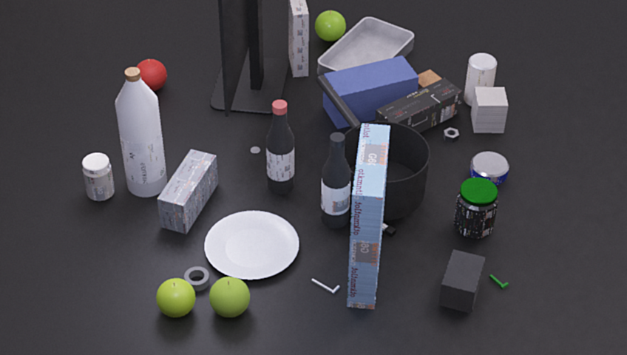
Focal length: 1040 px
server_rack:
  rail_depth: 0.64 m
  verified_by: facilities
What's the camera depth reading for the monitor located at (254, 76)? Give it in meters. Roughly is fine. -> 2.5
